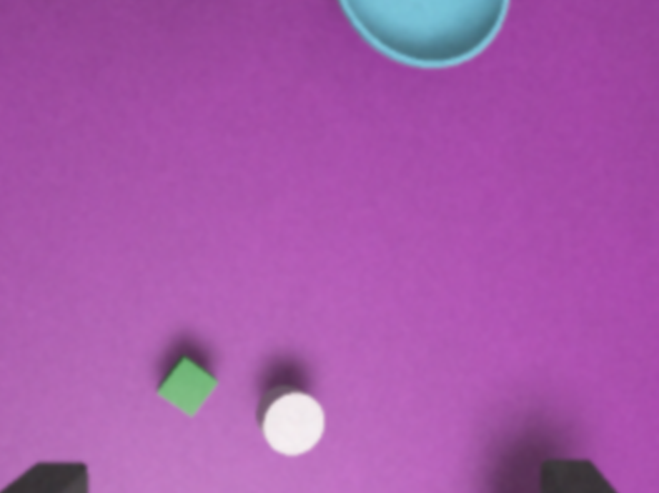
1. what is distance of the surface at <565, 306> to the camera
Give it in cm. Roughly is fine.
The camera is 43 centimetres from the surface at <565, 306>.
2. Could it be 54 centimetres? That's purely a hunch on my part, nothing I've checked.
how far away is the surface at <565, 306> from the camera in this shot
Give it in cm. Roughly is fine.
Looks like 43 centimetres.
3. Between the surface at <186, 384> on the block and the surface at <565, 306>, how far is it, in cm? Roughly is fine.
24 centimetres
